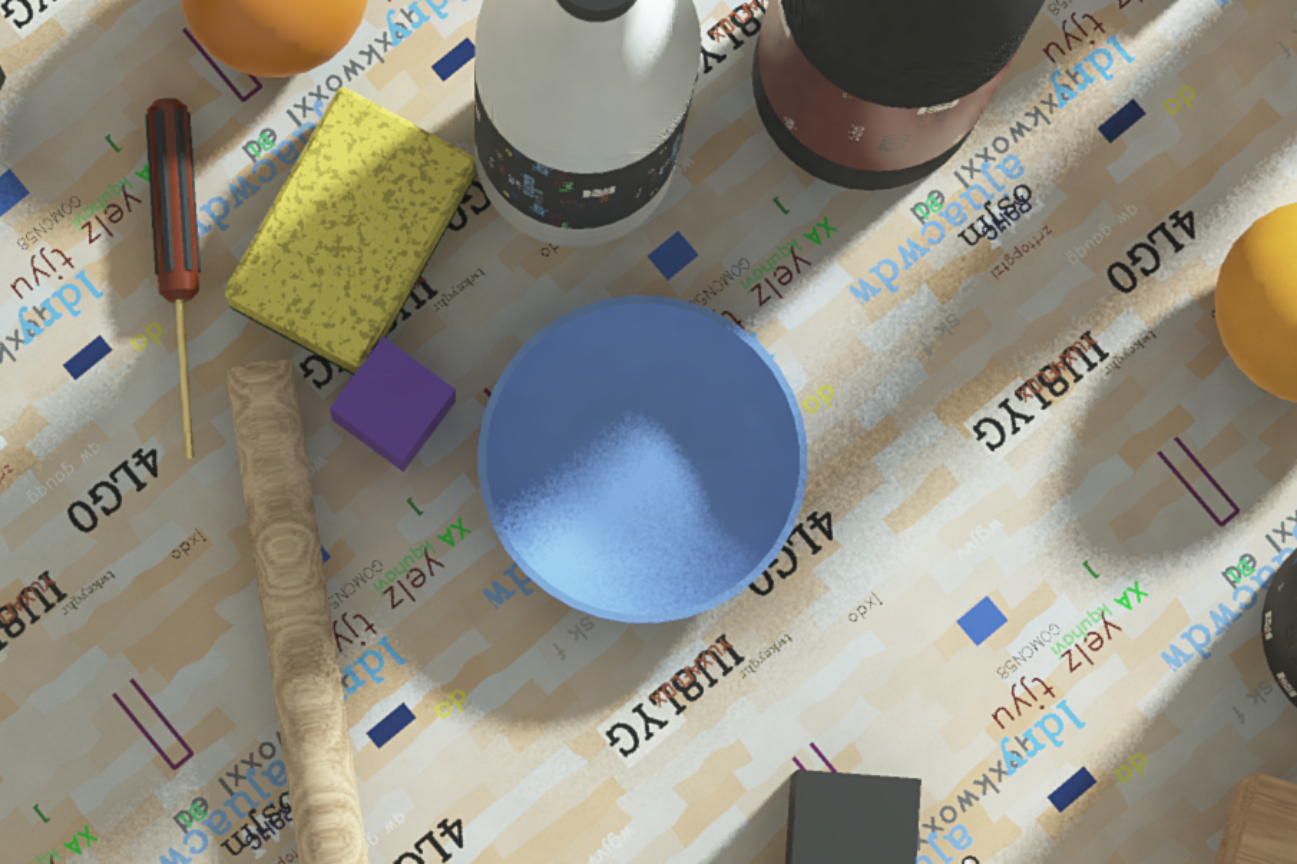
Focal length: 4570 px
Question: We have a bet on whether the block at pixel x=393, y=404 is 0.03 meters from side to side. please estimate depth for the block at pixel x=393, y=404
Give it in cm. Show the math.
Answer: Real size ≈ 3.5 cm
Edge pixels: (354, 376), (432, 432)
Size in the image = √((432 - 354)² + (432 - 376)²) = 96 px
Distance = focal length × real size / size in the image = 4570 × 3.5 / 96 = 166.6 cm
